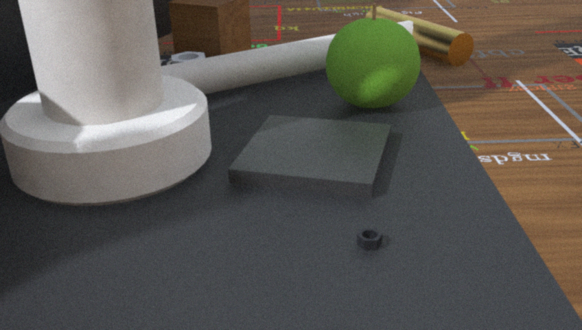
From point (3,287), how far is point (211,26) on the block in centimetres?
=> 29.5
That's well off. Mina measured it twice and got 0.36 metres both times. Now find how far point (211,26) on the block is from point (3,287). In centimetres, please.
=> 36
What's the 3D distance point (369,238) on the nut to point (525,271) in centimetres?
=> 7.8
